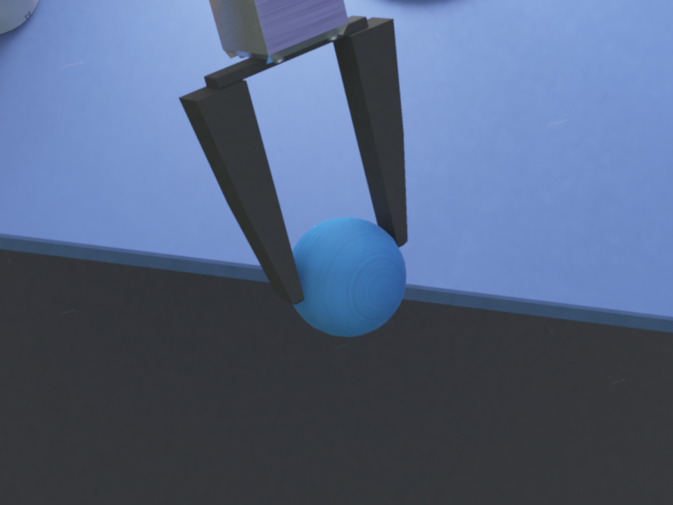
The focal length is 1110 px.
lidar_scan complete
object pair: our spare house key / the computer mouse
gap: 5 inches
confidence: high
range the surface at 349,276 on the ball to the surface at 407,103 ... 11 inches
